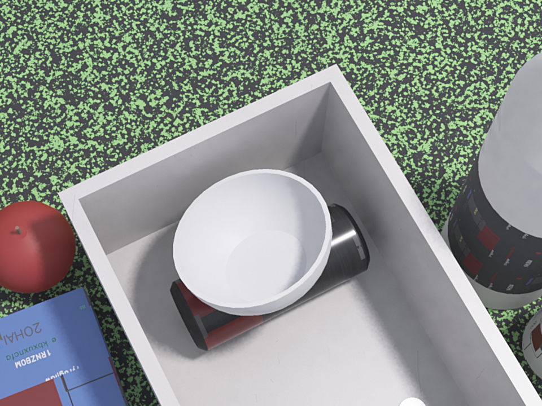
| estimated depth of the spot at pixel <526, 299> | 0.774 m |
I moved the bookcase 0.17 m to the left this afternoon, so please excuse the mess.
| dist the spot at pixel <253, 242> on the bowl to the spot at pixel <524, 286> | 0.184 m |
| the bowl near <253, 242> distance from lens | 0.749 m |
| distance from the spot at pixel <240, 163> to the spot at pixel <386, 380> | 0.183 m |
